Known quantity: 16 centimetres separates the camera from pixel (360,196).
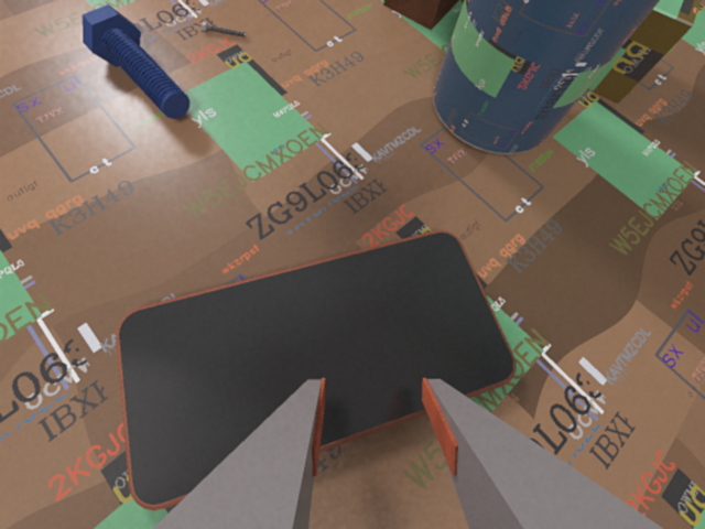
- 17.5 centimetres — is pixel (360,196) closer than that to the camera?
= yes
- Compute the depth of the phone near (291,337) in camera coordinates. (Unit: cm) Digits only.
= 12.8
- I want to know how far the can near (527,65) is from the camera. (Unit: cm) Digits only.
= 13.1
